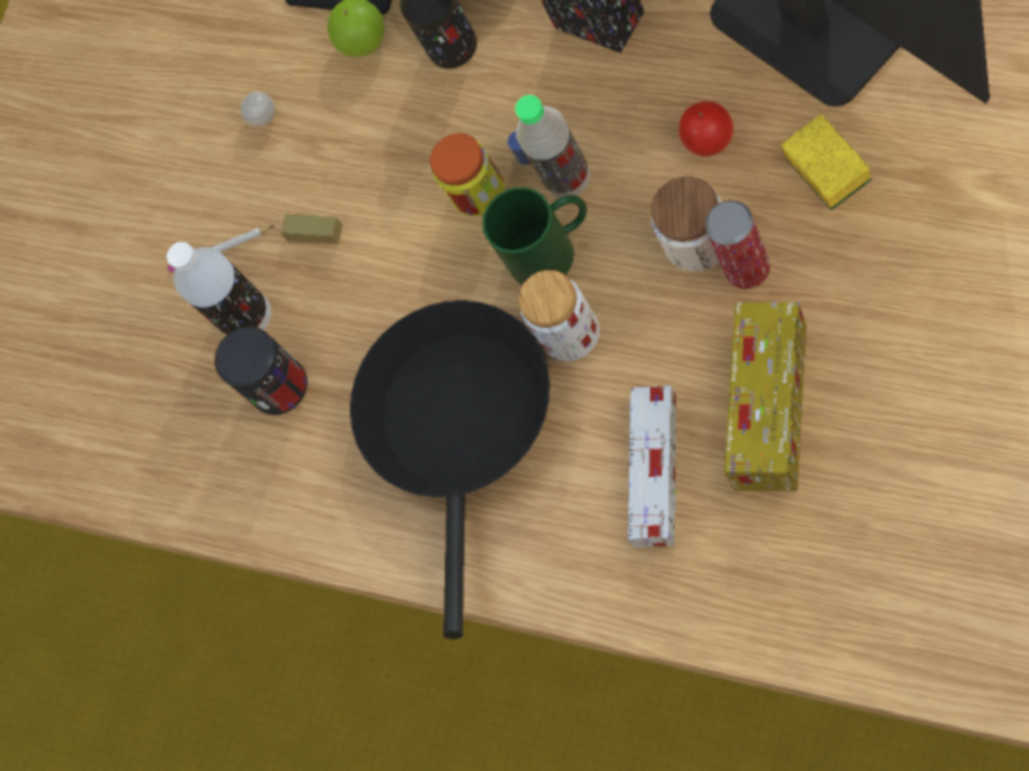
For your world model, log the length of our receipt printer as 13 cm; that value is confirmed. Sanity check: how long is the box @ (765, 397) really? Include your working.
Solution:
Distance from the camera ≈ 212.6 cm
Edges: (760, 490), (770, 302)
Apparent span = √((770 - 760)² + (490 - 302)²) = 188 px
Focal length ≈ 1940 px
True span = distance from the camera · apparent span / focal length = 212.6 · 188 / 1940 = 20.6 cm
